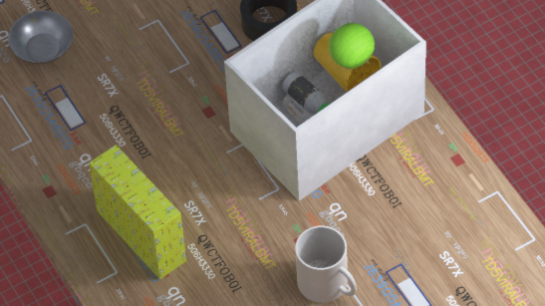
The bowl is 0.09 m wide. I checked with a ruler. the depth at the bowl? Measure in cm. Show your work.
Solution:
Actual span = 9.0 cm (your figure)
Endpoints: (20, 57), (61, 16)
Span in the image = sqrt((61 - 20)**2 + (57 - 16)**2) = 58 px
Focal length ~ 2460 px
Distance from the camera = focal length * actual span / span in the image = 2460 * 9.0 / 58 = 381.7 cm
